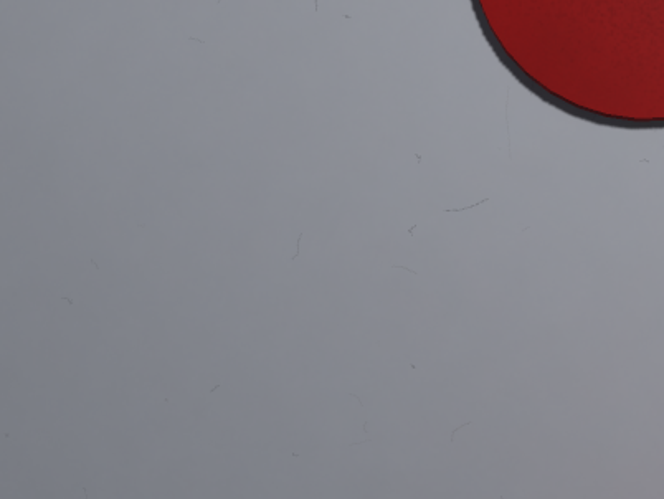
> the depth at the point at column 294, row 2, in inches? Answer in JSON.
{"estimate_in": 41.1}
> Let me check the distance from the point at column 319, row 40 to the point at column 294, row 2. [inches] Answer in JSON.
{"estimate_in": 0.5}
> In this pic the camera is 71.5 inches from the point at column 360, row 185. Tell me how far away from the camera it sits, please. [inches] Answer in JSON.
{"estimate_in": 71.5}
